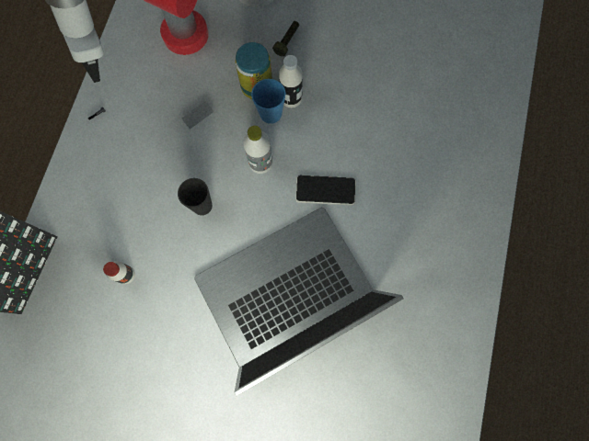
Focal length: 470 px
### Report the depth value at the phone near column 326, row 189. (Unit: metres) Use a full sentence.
The camera sees the phone near column 326, row 189 at a depth of 1.138 m.

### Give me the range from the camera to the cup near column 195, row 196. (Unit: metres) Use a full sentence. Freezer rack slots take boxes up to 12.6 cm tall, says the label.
The camera sees the cup near column 195, row 196 at a depth of 1.124 m.

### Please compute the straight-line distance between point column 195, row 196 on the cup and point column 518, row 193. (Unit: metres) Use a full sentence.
A string stretched from point column 195, row 196 on the cup to point column 518, row 193 would measure 1.477 m.

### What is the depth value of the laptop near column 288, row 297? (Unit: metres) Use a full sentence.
Seen from the camera, the laptop near column 288, row 297 lies at a depth of 1.069 m.

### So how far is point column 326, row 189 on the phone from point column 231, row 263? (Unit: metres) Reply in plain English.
Straight-line distance, point column 326, row 189 on the phone to point column 231, row 263: 0.284 m.

